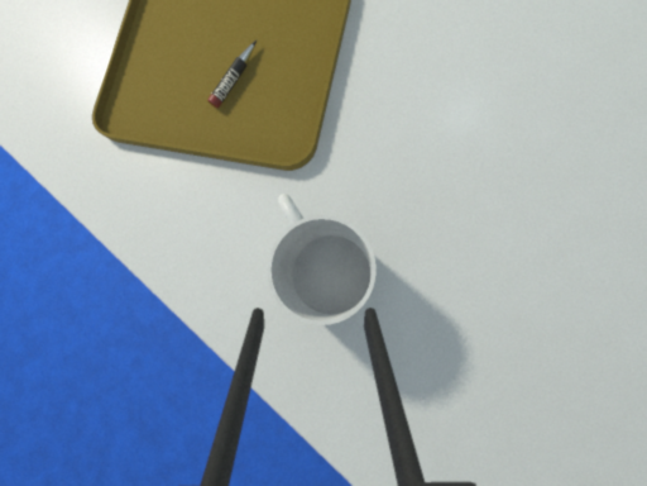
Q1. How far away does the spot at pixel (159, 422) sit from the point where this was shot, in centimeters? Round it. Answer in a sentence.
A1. I'd estimate 121cm.

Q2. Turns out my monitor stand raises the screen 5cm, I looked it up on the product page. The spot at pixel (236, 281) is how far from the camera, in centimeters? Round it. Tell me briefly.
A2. Approximately 32cm.

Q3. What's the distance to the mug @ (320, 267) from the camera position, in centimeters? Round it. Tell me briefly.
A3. Close to 31cm.

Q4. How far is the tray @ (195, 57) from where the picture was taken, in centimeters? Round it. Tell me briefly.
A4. About 36cm from the camera.

